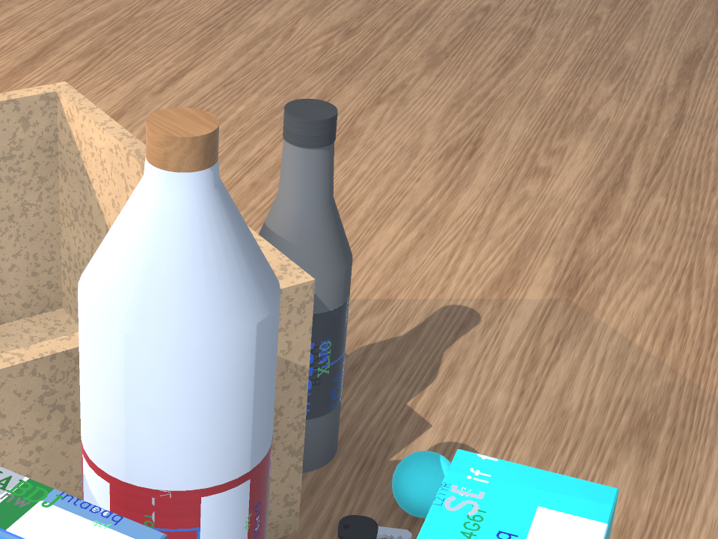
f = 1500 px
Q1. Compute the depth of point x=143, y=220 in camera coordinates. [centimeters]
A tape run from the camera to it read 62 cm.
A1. 62 cm

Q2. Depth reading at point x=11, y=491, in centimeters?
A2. 63.3 cm

